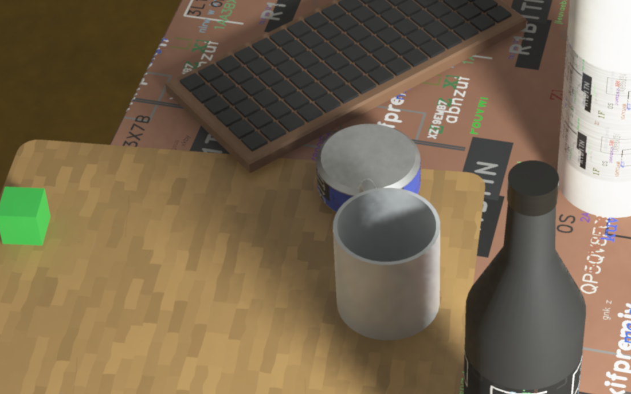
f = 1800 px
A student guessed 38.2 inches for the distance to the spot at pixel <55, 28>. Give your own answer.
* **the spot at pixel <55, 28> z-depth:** 113.1 inches
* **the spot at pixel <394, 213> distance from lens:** 54.2 inches
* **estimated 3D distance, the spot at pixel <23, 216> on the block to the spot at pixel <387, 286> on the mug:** 12.2 inches
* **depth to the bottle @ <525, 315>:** 43.3 inches
